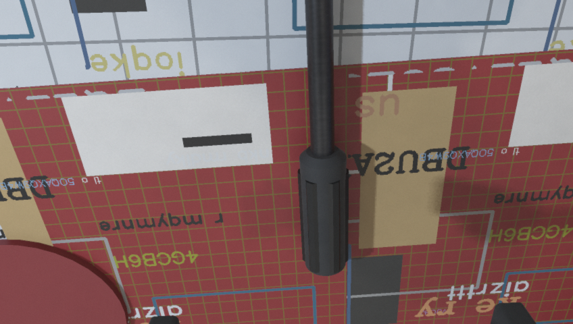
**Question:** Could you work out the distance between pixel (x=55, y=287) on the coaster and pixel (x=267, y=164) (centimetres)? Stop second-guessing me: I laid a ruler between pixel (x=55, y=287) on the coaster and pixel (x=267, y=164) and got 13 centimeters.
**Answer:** 13 centimeters.

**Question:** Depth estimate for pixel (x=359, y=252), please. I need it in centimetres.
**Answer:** Approx. 24.3 centimeters.

